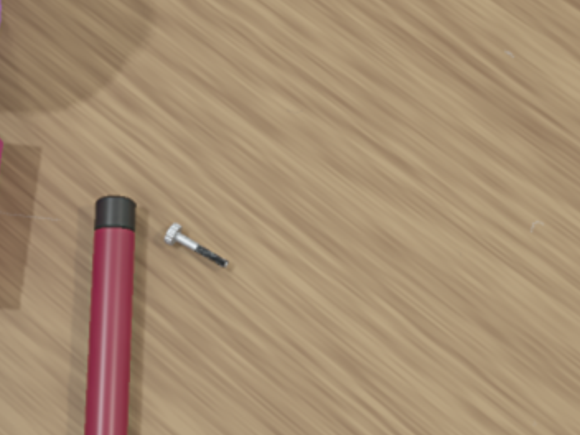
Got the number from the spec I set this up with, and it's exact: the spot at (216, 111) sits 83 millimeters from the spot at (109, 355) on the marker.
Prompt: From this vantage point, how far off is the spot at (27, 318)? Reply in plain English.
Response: Seen from the camera, the spot at (27, 318) lies at a depth of 322 millimeters.

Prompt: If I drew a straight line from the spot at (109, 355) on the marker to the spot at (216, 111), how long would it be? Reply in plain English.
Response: Going straight from the spot at (109, 355) on the marker to the spot at (216, 111) covers 83 millimeters.

